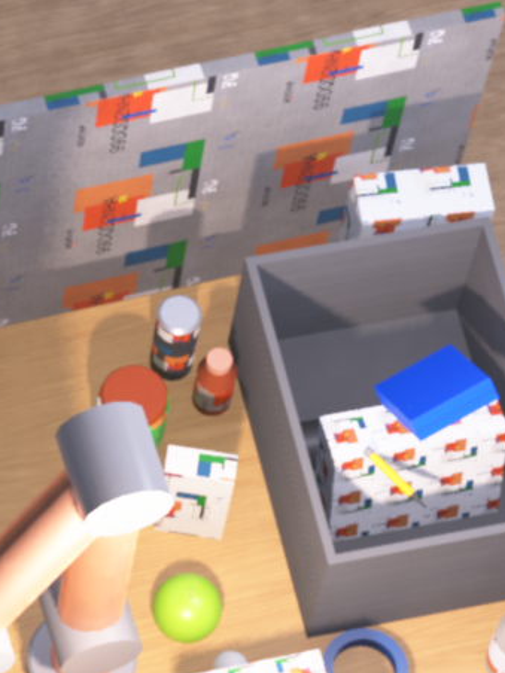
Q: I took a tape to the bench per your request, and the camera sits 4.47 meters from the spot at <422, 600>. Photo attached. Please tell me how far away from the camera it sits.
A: 4.47 meters
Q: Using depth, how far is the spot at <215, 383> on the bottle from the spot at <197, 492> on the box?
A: 0.17 meters
